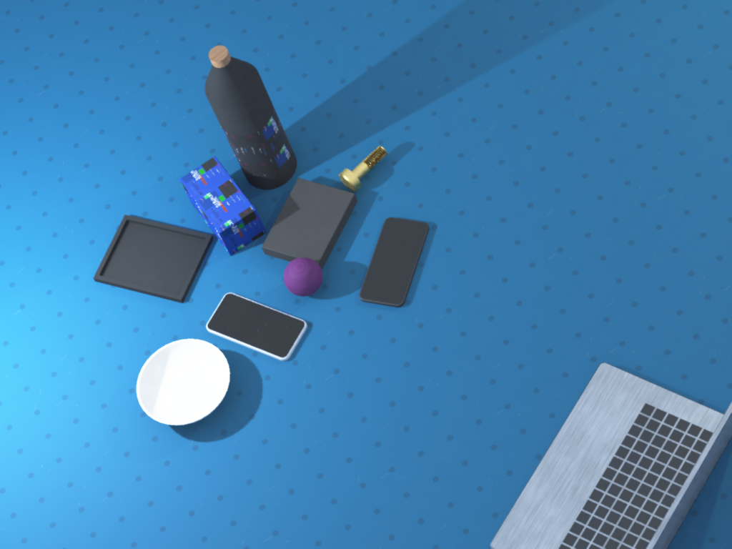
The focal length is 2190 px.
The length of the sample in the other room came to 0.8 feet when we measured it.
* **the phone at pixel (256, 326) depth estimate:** 11.1 feet
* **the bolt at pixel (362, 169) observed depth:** 11.4 feet
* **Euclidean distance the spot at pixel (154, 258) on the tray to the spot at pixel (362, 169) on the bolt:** 1.2 feet
